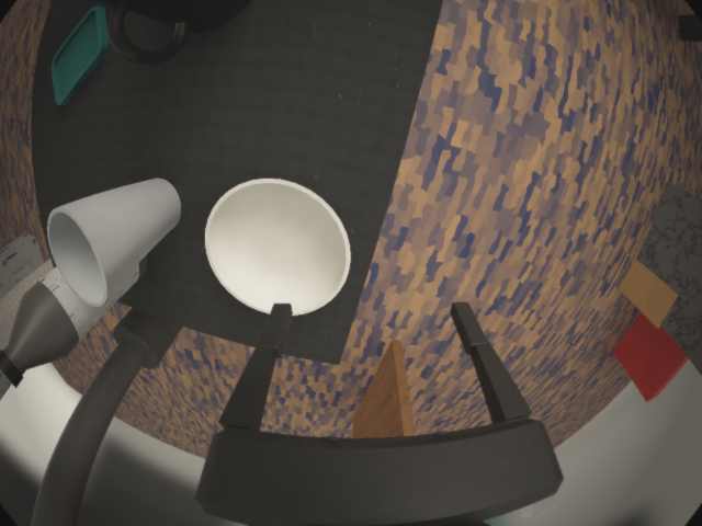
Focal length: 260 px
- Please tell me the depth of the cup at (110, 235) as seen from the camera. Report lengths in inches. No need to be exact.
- Somewhere near 4 inches.
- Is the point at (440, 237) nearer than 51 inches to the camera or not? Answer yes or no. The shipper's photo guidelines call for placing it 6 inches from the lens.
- Yes
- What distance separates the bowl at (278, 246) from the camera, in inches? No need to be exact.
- Maybe 8 inches.
